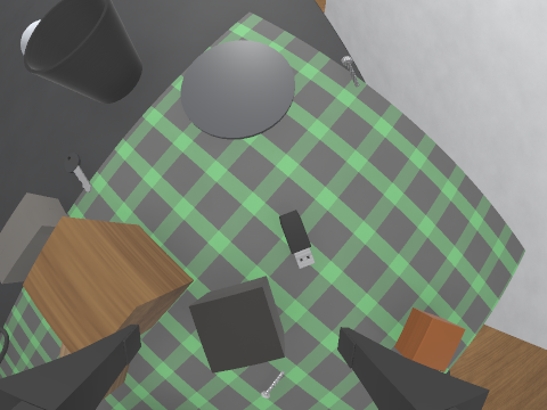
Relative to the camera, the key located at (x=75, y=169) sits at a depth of 8.5 in.
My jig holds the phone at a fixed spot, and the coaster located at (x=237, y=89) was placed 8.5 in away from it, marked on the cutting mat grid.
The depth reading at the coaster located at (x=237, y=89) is 8.5 in.
